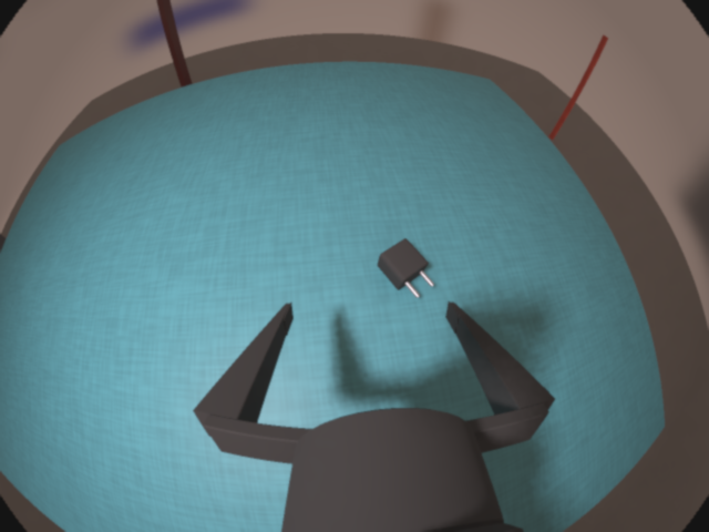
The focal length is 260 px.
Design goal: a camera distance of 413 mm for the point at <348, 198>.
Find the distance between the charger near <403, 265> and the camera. 232 mm
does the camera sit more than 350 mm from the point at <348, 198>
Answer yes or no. no
